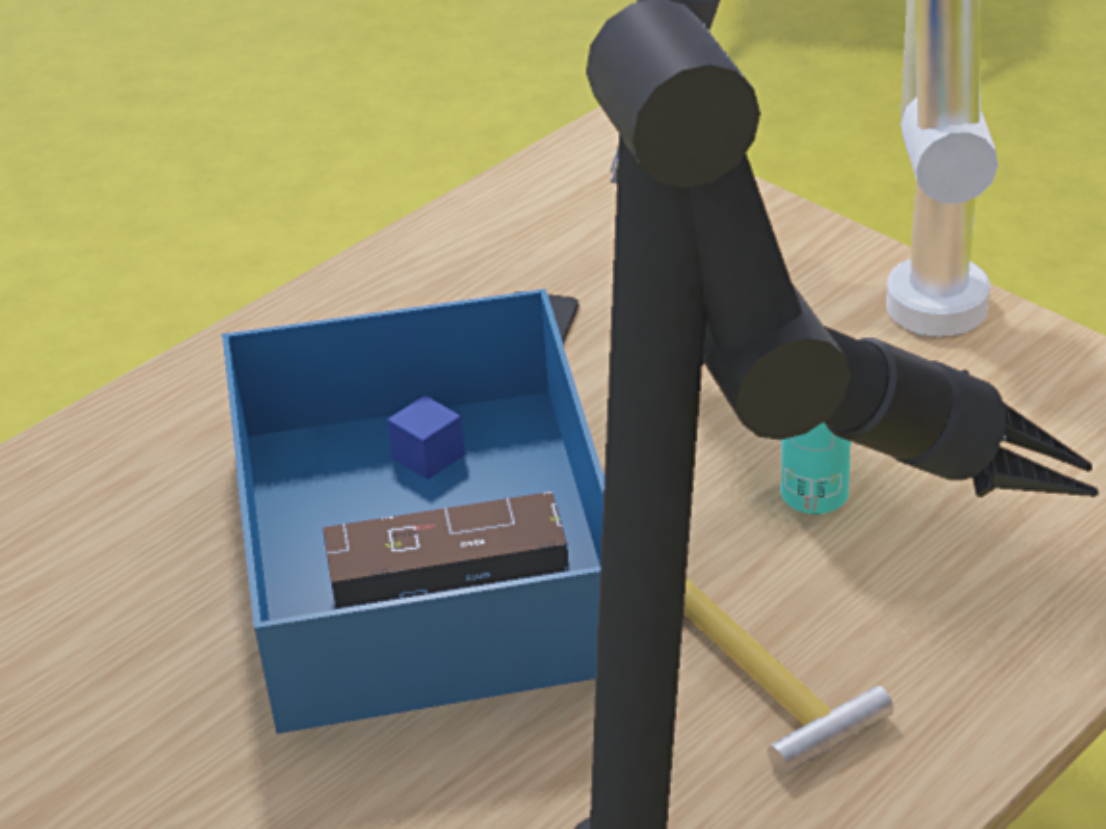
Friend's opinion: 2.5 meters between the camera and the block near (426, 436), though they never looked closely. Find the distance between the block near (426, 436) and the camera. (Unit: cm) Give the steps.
True span ≈ 7.2 cm
Opposite edges: (395, 457), (458, 416)
Span in the image = √((458 - 395)² + (457 - 416)²) = 75 px
Focal length ≈ 2150 px
Distance from the camera = focal length × true span / span in the image = 2150 × 7.2 / 75 = 206.4 cm
